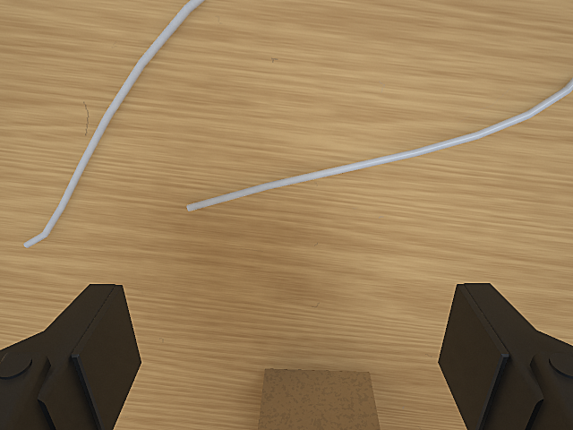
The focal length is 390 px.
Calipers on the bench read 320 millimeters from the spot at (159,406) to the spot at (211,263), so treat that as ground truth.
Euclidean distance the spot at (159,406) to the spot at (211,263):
320 millimeters
